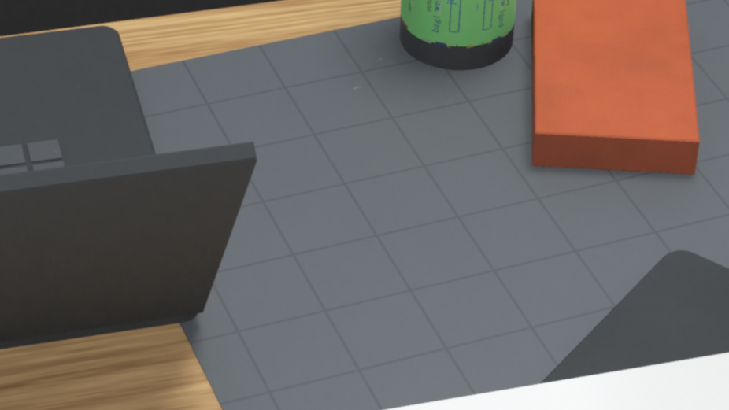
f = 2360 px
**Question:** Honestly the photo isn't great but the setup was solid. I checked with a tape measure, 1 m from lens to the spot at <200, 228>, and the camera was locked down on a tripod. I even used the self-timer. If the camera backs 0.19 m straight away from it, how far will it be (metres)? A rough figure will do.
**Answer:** 1.19 m

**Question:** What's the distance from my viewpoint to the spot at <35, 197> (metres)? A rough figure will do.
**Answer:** 0.92 m

